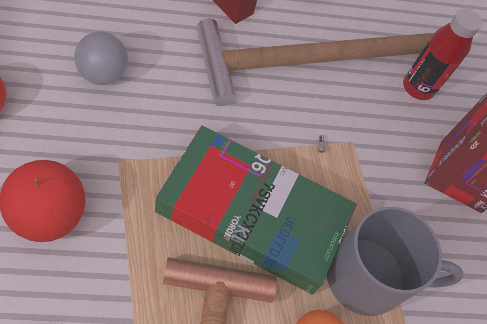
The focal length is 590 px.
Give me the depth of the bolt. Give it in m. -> 0.684m
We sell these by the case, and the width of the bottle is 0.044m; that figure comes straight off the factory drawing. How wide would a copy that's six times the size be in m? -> 0.264m
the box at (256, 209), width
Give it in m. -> 0.107m
